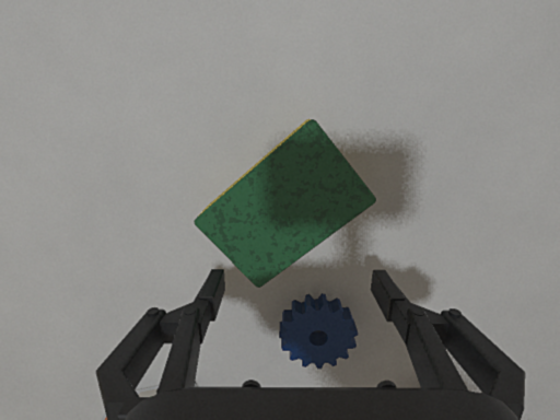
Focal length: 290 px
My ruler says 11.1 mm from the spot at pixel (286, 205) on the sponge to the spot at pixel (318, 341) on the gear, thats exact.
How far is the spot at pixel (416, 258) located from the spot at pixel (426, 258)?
0.6 centimeters

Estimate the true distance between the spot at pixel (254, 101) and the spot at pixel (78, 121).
10.6 centimeters

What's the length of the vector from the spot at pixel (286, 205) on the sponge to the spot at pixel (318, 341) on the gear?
That 11.1 mm doesn't fit this picture. I'd estimate 11.1 centimeters.

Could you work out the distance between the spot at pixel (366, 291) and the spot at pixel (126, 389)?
15.7 centimeters

